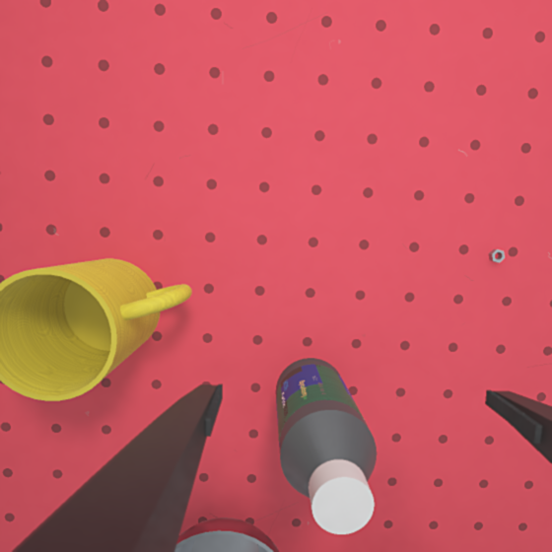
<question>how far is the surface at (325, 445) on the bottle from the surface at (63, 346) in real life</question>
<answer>Roughly 19.8 centimeters</answer>
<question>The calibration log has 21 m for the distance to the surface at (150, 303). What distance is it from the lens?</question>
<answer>It looks closer to 20.6 centimeters, so I'd double-check that 21 m.</answer>
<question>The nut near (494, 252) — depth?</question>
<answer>Roughly 27.6 centimeters</answer>
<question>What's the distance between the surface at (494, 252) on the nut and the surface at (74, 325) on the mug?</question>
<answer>Roughly 33.8 centimeters</answer>
